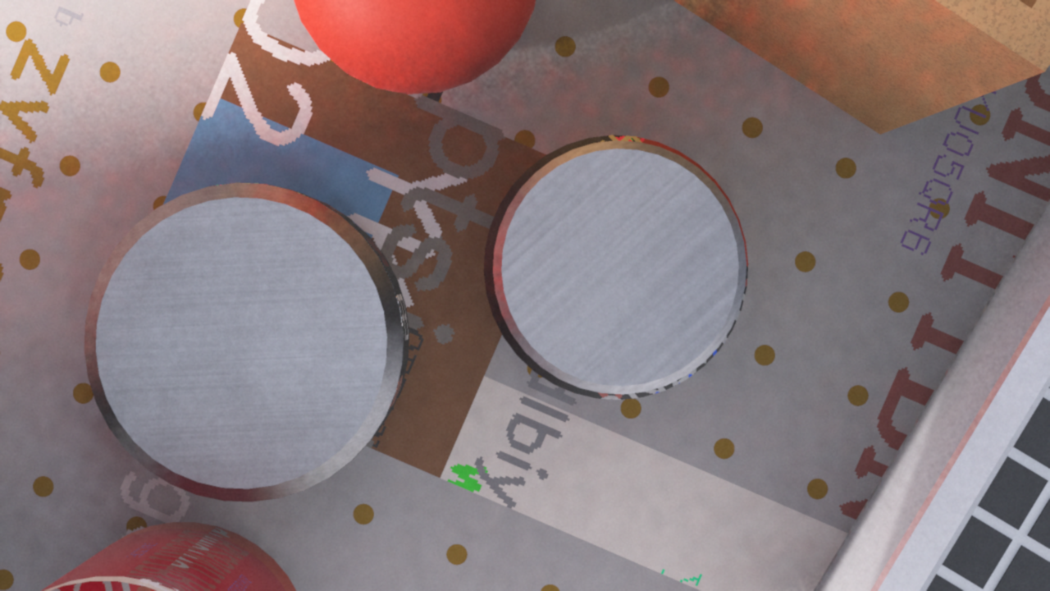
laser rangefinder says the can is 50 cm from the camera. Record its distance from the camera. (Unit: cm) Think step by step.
Depth = 50.0 cm (your figure)
Answer: 50.0 cm
